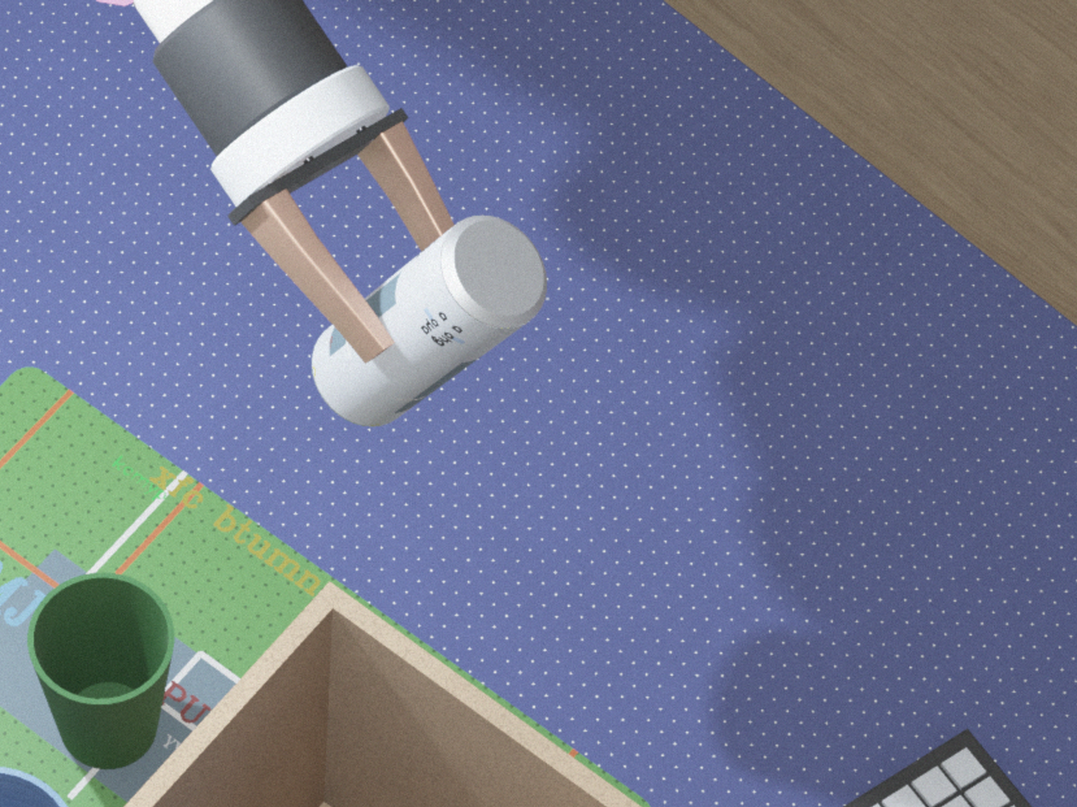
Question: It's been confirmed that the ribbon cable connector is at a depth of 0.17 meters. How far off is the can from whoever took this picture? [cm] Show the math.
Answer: Actual span ≈ 5.1 cm
Endpoints: (392, 276), (464, 367)
Span in the image = √((464 − 392)² + (367 − 276)²) = 116 px
Focal length ≈ 3440 px
Depth = focal length × actual span ÷ span in the image = 3440 × 5.1 ÷ 116 = 151.2 cm
